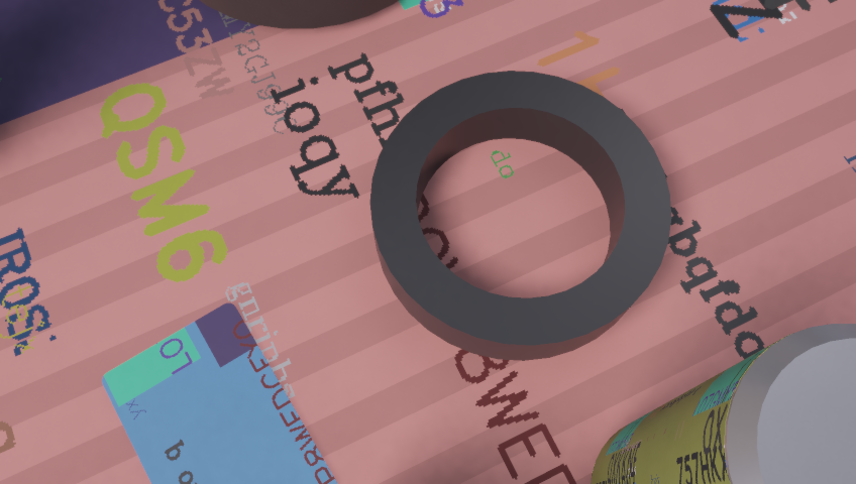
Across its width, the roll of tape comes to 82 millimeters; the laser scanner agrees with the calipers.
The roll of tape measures 82 millimeters across.
